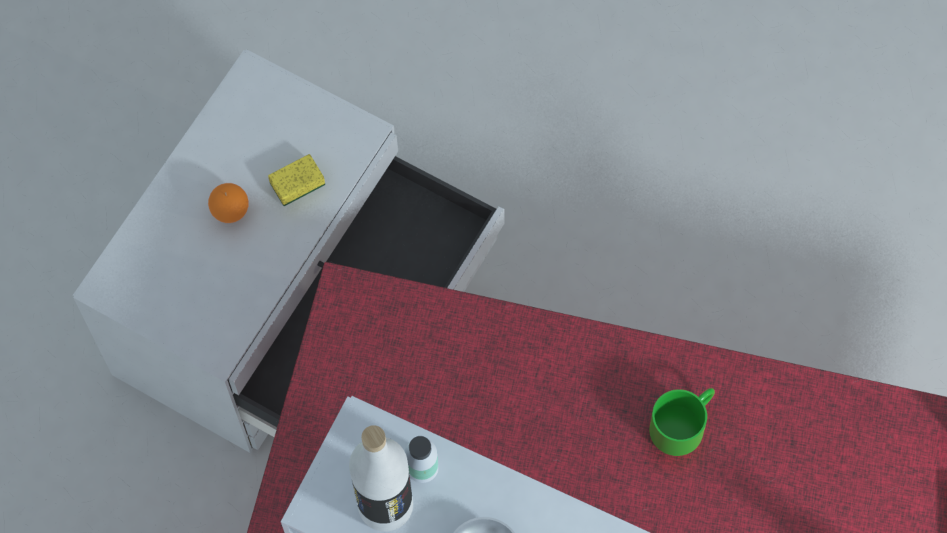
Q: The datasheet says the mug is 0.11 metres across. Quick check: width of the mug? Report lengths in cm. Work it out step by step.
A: Physical span = 11.0 cm, as given
So the width is 11.0 cm.
